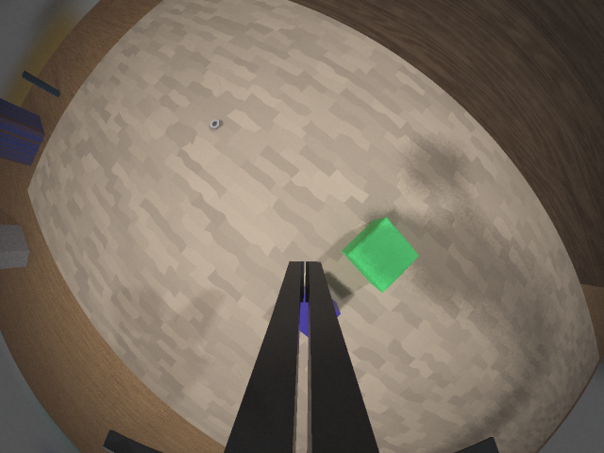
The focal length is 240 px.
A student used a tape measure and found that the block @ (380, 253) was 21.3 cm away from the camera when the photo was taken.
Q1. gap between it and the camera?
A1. 21.3 cm

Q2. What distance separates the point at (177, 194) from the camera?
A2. 27.4 cm

